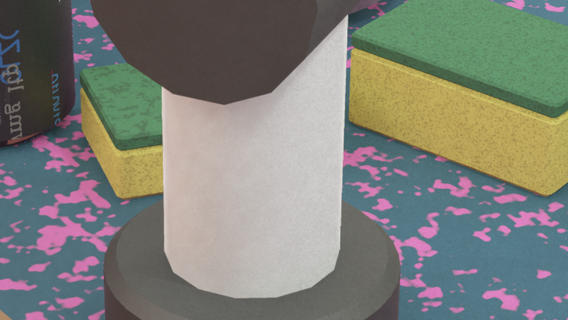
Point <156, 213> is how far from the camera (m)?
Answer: Around 0.628 meters
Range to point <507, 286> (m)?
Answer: Around 0.658 meters
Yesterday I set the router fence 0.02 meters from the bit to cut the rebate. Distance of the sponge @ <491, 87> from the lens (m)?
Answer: Around 0.703 meters
